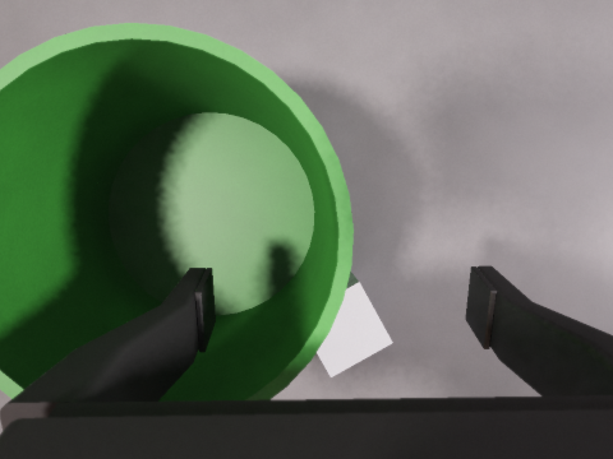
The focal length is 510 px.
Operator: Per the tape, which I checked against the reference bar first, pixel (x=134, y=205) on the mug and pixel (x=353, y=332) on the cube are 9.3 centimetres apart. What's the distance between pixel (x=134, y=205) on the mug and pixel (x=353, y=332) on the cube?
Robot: 9.3 centimetres
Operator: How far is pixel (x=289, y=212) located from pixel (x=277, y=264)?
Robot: 2.1 centimetres
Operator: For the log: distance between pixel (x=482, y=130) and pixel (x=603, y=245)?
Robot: 6.9 centimetres
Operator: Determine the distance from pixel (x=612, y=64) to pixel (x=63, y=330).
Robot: 21.5 centimetres
